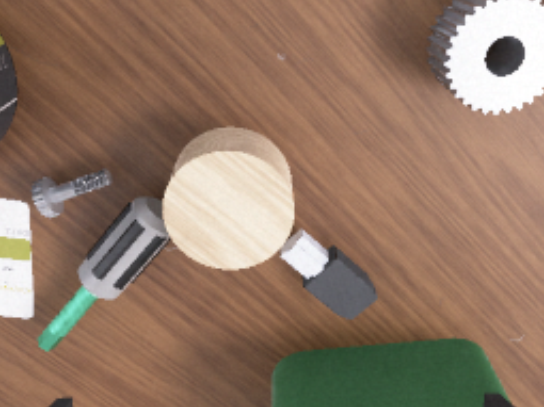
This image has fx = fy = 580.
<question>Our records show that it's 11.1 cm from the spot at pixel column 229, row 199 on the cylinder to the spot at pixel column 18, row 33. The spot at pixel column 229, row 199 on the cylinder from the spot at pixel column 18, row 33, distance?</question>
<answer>11.1 cm.</answer>
